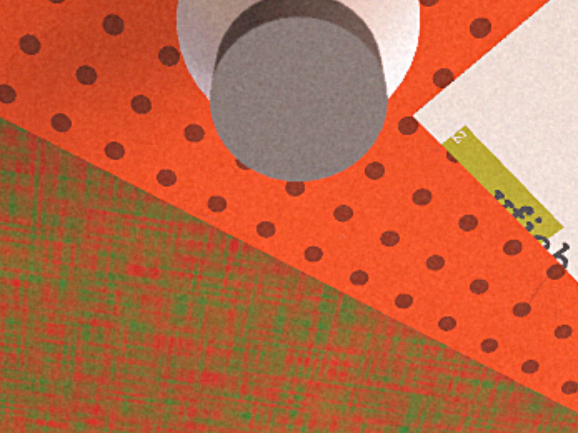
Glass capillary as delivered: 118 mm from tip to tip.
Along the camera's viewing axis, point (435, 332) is 343 mm out.
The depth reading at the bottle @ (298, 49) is 163 mm.
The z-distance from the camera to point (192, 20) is 191 mm.
